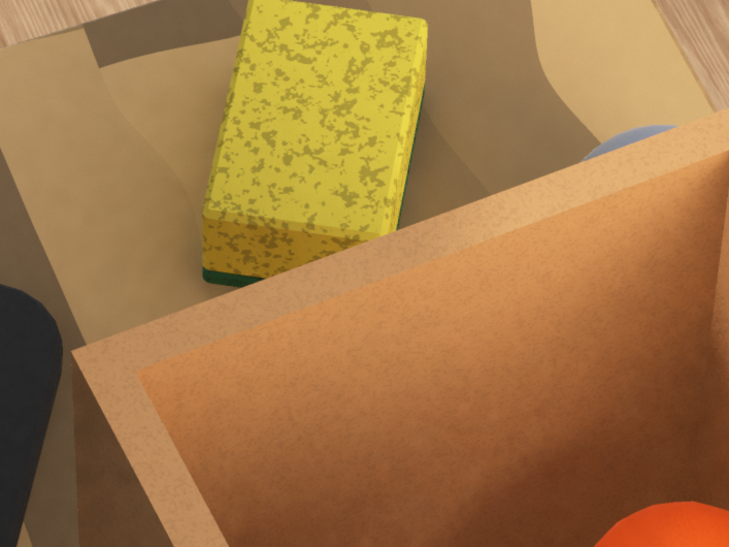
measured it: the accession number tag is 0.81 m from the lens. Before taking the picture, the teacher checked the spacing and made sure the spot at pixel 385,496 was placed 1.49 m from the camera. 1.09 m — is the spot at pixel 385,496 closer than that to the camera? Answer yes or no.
no
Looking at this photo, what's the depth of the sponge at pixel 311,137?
1.66 m
